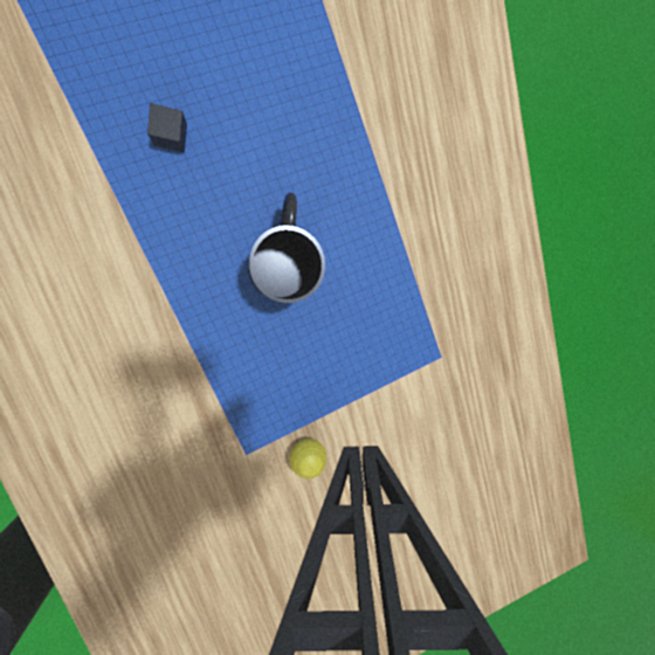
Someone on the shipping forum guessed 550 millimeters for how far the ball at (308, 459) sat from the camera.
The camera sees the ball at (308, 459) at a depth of 356 millimeters.
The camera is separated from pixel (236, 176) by 343 millimeters.
